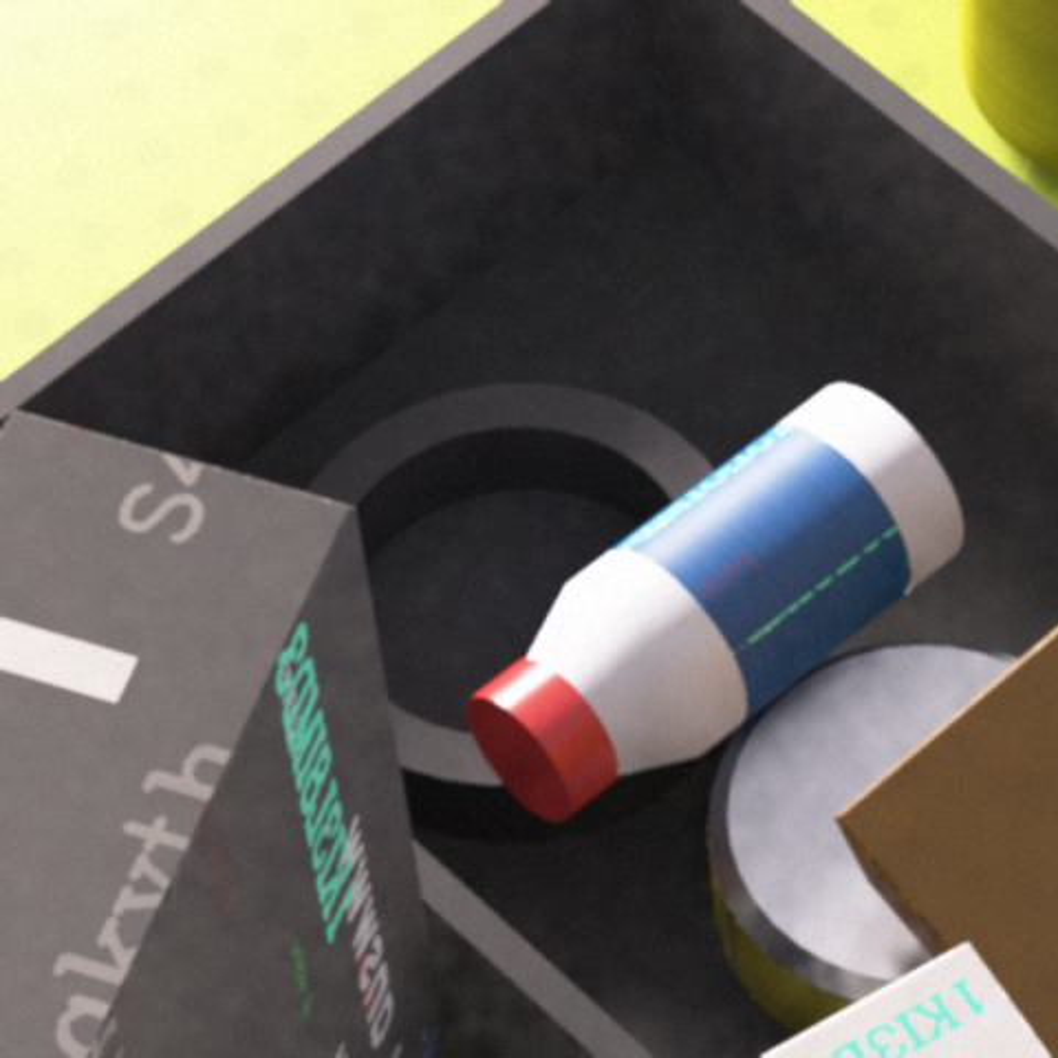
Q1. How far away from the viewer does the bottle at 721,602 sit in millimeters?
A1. 1020 mm

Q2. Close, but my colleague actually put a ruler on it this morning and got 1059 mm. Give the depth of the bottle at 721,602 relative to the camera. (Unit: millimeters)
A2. 1059 mm

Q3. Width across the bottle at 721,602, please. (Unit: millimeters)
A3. 44 mm

